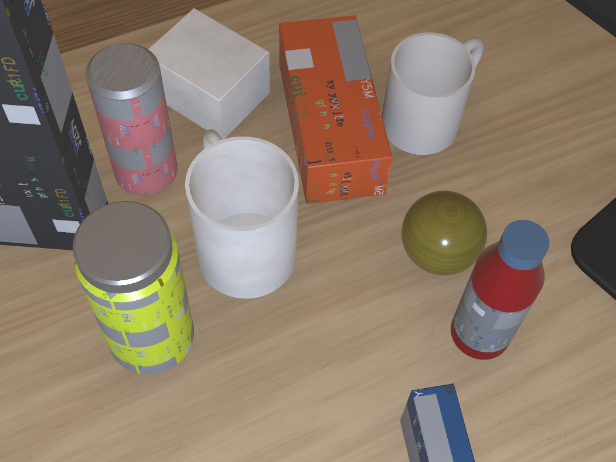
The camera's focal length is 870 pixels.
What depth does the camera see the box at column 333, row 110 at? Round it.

~0.71 m.

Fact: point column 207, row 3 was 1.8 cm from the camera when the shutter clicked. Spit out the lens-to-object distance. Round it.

It looks closer to 1.84 m, so I'd double-check that 1.8 cm.

